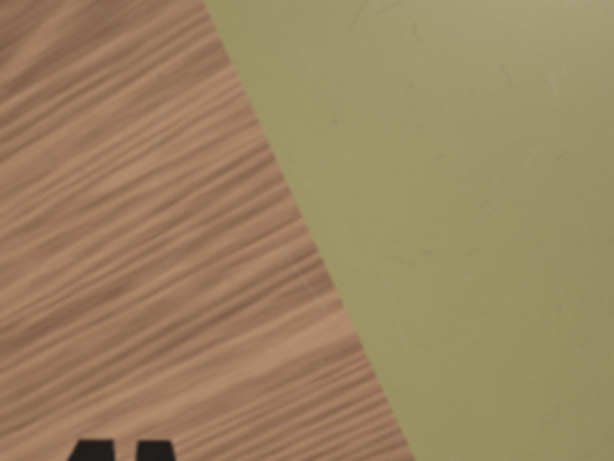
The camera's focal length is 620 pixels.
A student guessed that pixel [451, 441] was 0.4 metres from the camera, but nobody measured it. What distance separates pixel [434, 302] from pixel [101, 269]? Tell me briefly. Straight line: 0.11 metres.
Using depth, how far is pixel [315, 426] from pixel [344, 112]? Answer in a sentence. It's about 0.11 metres.
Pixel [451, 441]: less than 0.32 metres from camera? Yes.
